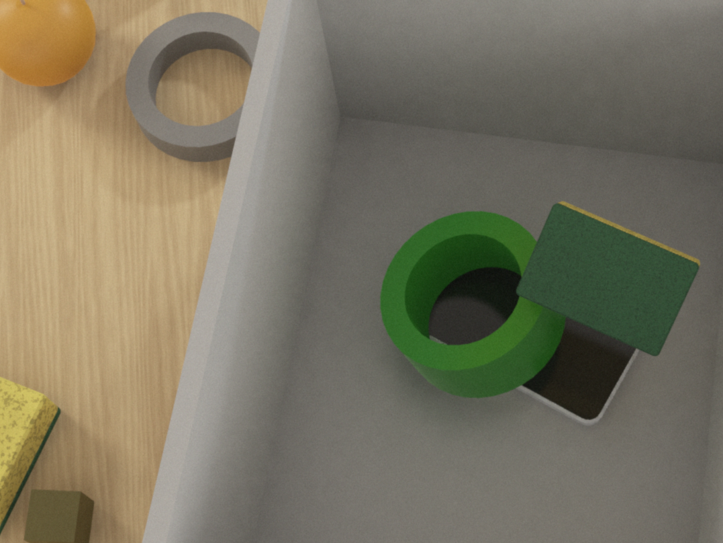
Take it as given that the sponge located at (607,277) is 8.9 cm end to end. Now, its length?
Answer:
8.9 cm
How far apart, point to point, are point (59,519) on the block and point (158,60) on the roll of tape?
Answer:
Approx. 33.6 cm
